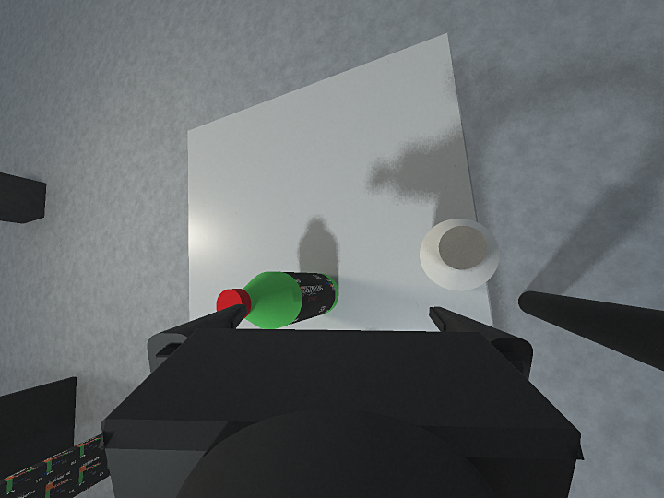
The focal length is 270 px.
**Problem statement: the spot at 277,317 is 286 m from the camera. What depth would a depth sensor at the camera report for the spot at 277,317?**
That 286 m doesn't fit this picture. I'd estimate 286 millimeters.

